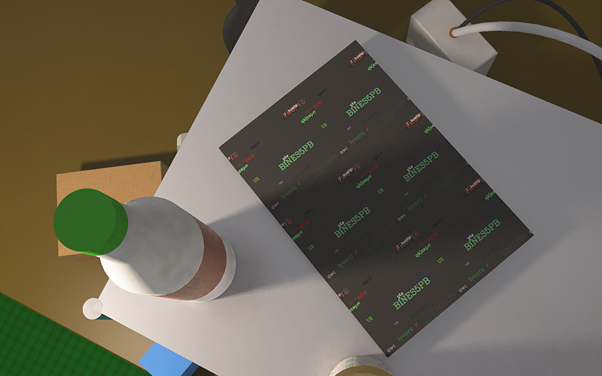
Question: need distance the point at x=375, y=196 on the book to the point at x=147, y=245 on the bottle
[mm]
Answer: around 222mm

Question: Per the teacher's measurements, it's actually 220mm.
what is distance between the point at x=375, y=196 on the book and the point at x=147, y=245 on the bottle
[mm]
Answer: 220mm

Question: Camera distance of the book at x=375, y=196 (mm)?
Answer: around 506mm

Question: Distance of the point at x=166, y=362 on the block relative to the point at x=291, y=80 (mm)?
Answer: around 461mm

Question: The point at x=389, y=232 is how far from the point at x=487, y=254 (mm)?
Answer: around 76mm

